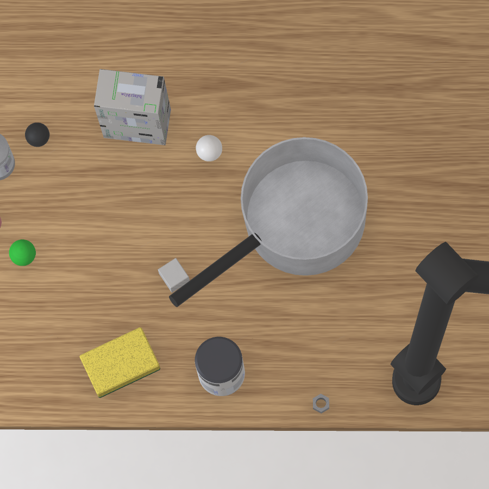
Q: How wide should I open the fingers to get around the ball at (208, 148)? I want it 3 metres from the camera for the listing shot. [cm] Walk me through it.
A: Distance from the camera ≈ 426.3 cm
Edges: (196, 148), (221, 148)
Span in pixels = 221 - 196 = 25 px
Focal length ≈ 2650 px
True span = distance from the camera × span in pixels / focal length = 426.3 × 25 / 2650 = 4.0 cm
